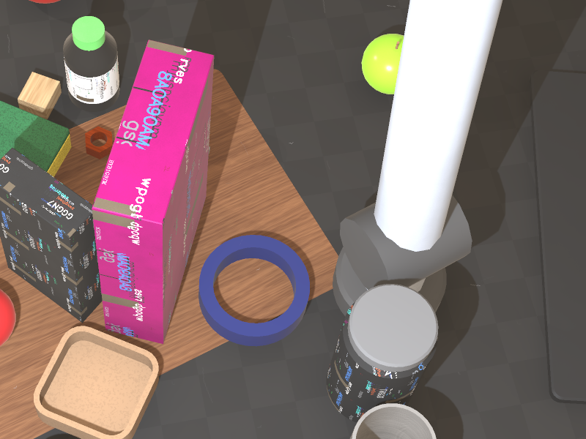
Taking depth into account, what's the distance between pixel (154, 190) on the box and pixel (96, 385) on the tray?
256 mm

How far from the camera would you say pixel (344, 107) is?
1301 mm

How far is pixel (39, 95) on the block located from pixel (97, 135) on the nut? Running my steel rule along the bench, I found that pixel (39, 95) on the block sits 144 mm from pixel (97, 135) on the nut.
144 mm

